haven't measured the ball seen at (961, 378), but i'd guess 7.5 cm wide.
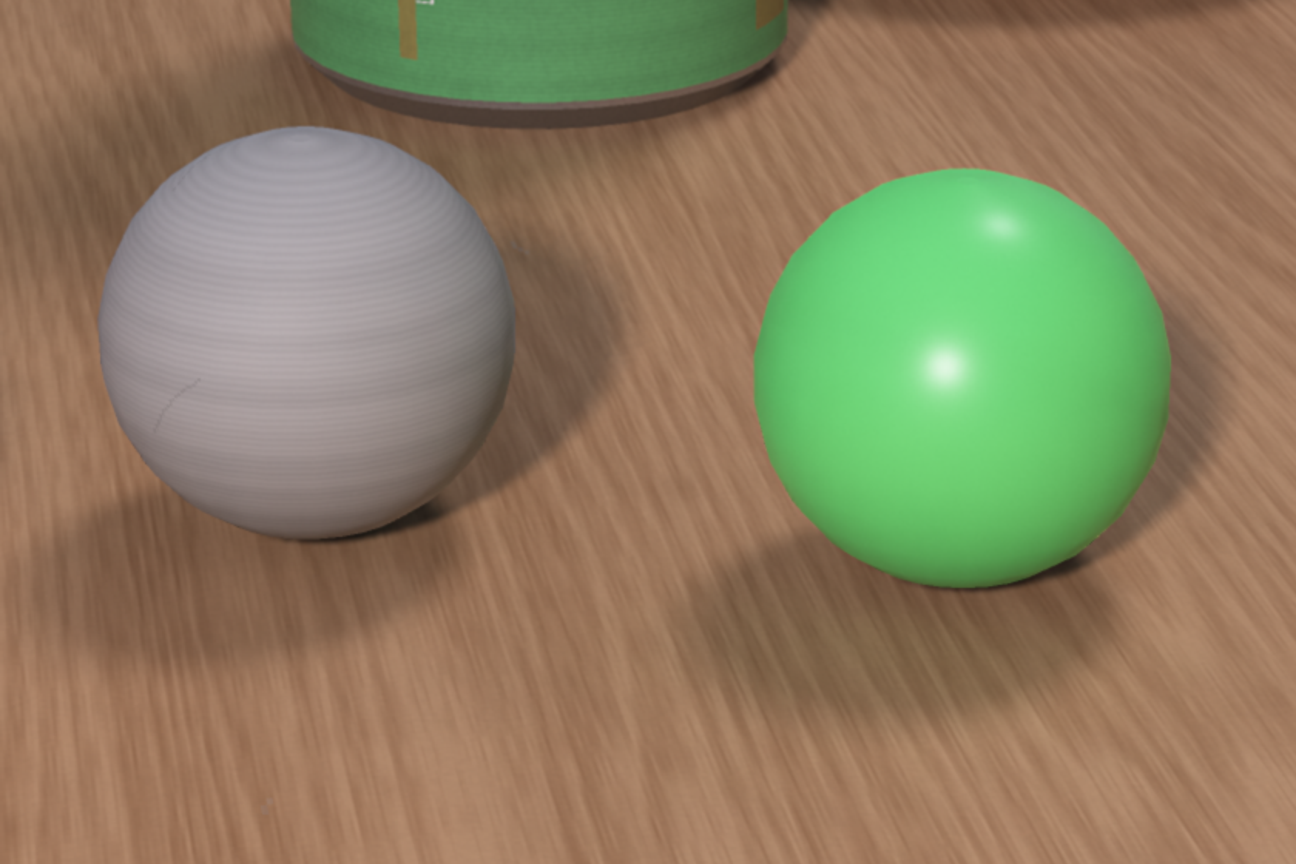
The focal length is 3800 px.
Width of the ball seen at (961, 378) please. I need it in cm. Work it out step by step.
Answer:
Depth ≈ 35.4 cm
Opposite edges: (755, 378), (1170, 378)
Size in the image = 1170 - 755 = 415 px
True size = depth × size in the image / focal length = 35.4 × 415 / 3800 = 3.9 cm
